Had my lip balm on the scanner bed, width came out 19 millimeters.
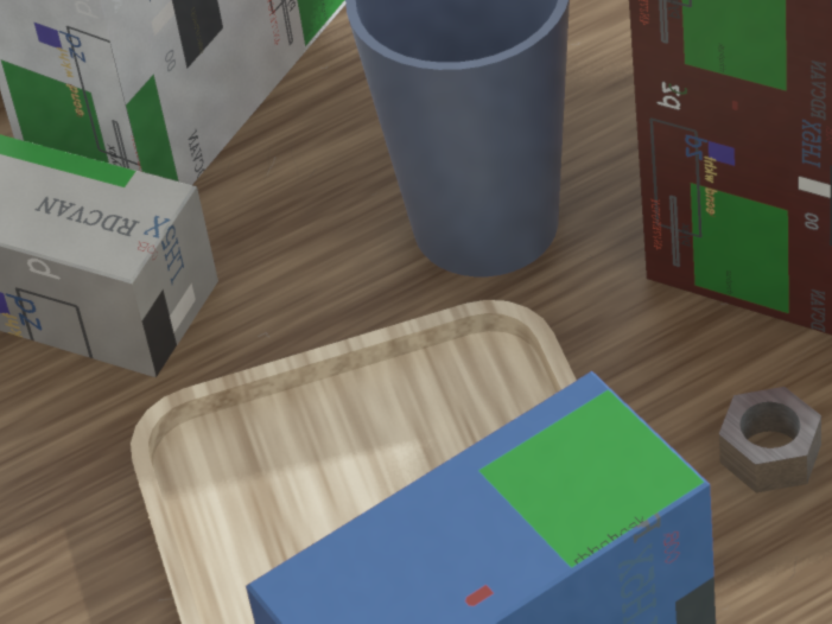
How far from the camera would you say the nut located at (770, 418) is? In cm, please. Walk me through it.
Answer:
Real size ≈ 2.9 cm
Edges: (719, 448), (820, 431)
Size in the image = √((820 − 719)² + (448 − 431)²) = 102 px
Focal length ≈ 2700 px
Depth = focal length × real size / size in the image = 2700 × 2.9 / 102 = 76.8 cm
